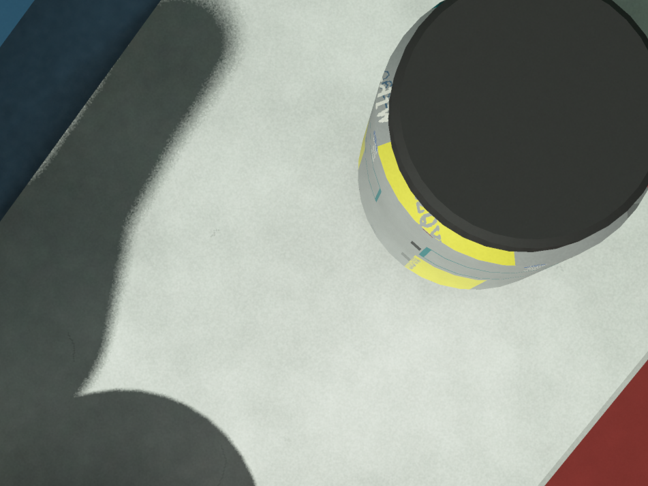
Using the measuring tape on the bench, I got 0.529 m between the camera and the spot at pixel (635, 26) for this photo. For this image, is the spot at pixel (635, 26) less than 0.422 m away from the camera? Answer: nope
